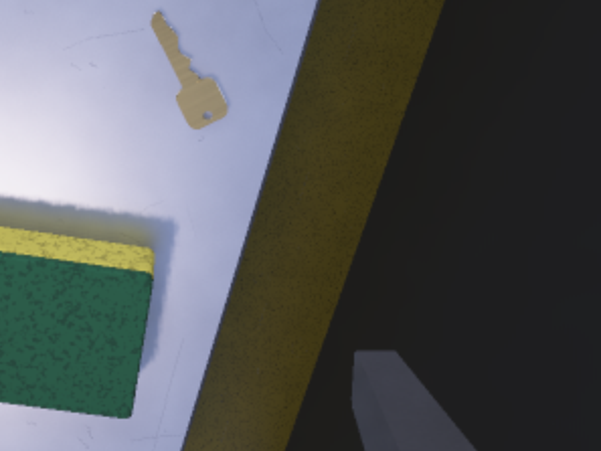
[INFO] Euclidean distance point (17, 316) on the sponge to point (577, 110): 62.4 centimetres.
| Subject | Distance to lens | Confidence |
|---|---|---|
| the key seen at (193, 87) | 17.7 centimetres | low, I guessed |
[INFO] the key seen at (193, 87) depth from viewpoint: 37.6 centimetres.
